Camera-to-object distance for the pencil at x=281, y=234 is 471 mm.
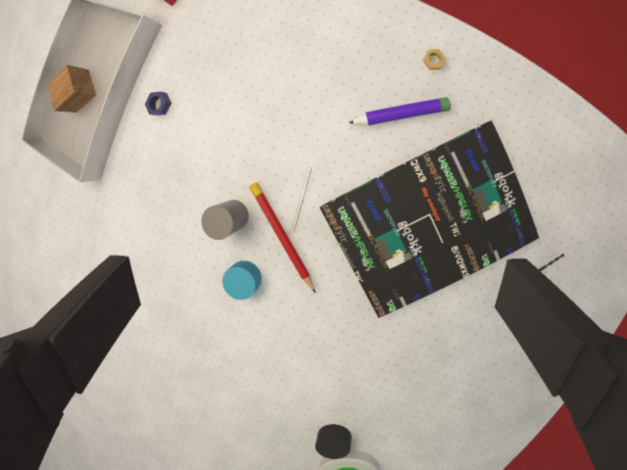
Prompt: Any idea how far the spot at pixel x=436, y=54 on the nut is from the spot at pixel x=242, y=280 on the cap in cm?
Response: It comes to 39.7 centimetres.

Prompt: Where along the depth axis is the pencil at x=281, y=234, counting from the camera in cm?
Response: 47.1 centimetres, as you mentioned.

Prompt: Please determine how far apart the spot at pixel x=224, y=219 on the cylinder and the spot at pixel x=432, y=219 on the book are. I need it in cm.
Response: Straight line: 26.2 centimetres.

